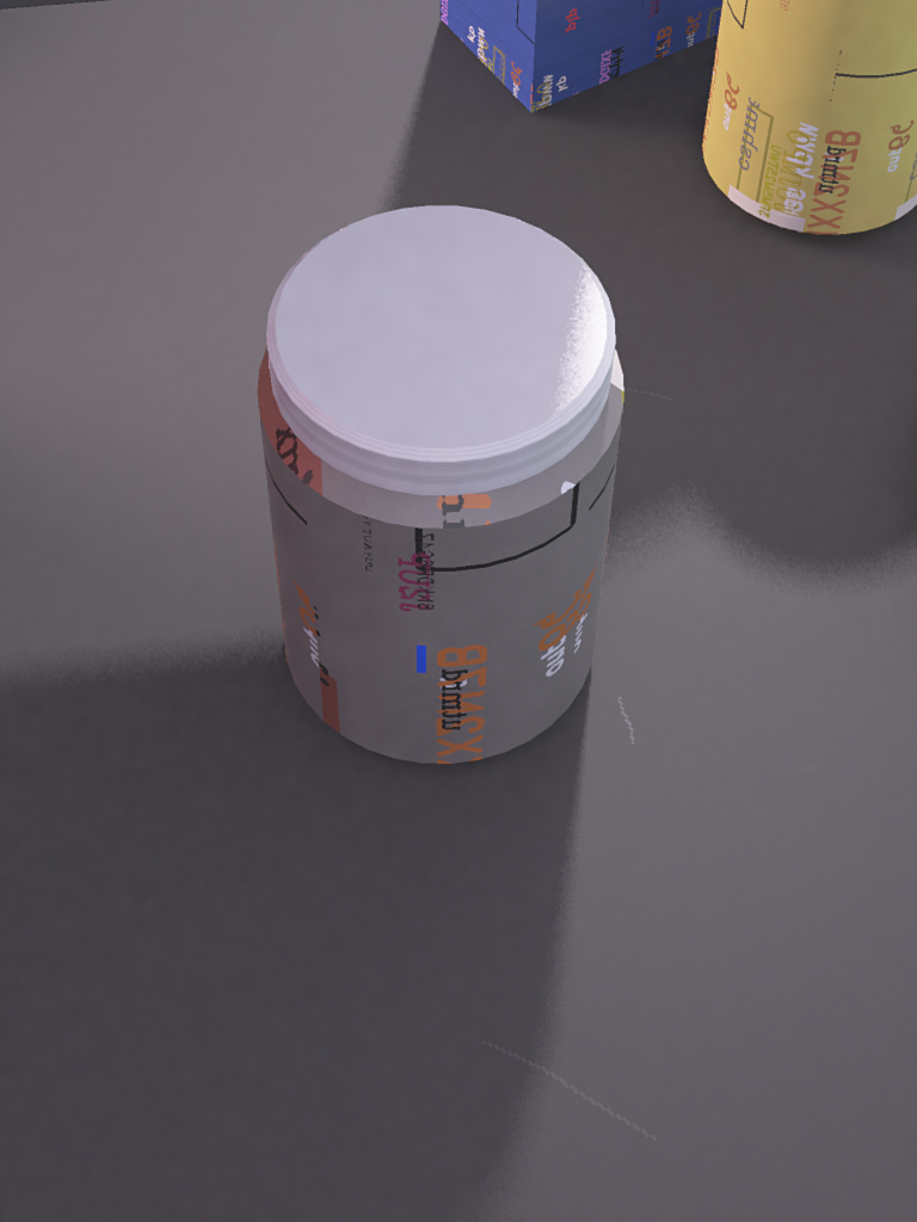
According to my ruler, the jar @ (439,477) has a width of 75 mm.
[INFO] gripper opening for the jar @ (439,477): 75 mm
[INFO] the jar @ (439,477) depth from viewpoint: 387 mm
